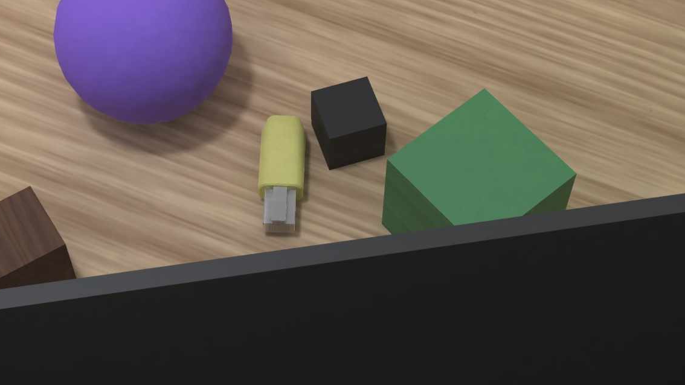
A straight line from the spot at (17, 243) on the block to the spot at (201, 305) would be 17.3 cm long.
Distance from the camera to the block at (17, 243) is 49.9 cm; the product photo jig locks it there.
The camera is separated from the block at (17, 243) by 49.9 cm.
